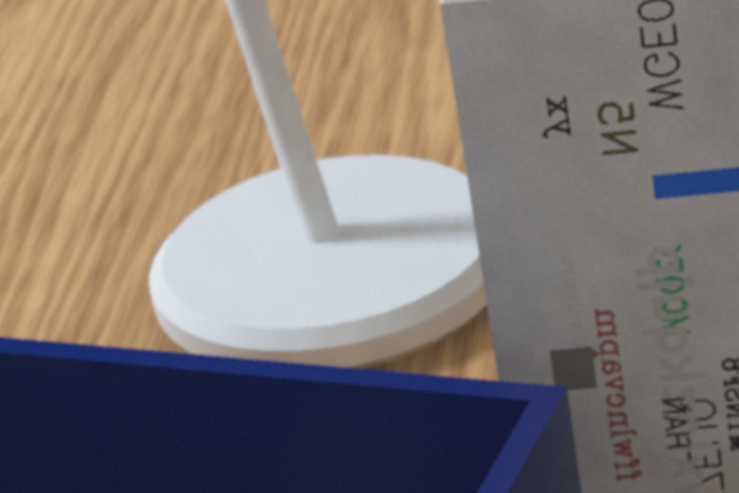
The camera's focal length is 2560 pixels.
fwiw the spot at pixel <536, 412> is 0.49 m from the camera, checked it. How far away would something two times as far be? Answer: 0.98 m
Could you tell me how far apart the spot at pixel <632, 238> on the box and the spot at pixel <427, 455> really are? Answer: Around 0.061 m
